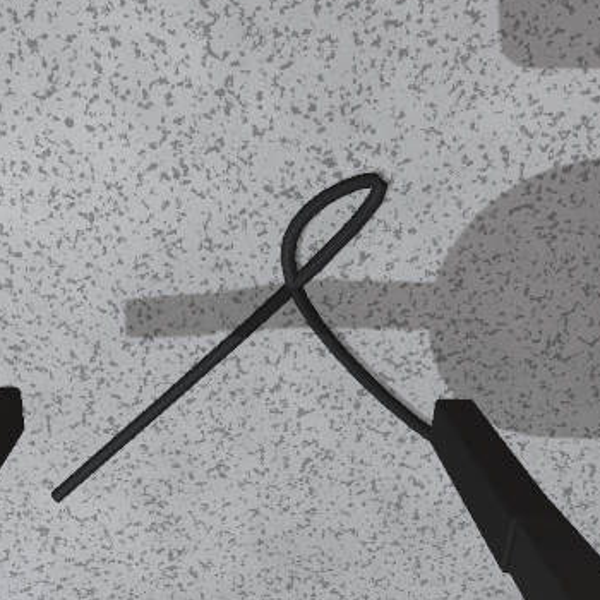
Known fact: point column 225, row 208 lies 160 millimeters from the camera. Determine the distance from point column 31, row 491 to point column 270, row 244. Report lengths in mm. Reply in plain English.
128 millimeters
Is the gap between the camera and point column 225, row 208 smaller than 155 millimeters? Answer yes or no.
no
